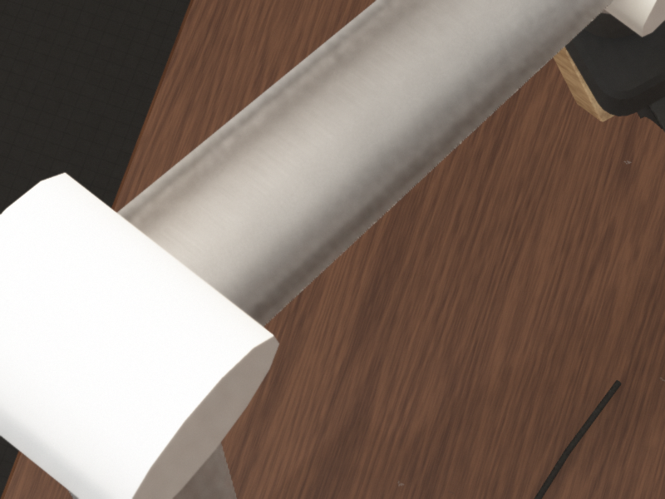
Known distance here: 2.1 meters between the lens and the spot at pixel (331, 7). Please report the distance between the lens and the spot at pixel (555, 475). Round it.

Approx. 2 meters.

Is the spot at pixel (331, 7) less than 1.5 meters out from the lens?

Nope.

